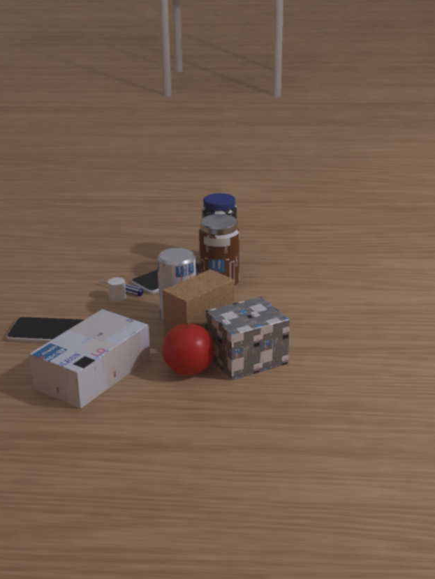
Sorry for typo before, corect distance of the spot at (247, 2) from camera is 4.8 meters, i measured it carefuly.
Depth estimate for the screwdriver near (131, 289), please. Around 1.58 meters.
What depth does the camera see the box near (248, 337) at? Around 1.3 meters.
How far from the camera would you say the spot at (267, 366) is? Around 1.34 meters.
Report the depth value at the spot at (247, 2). 4.8 meters.
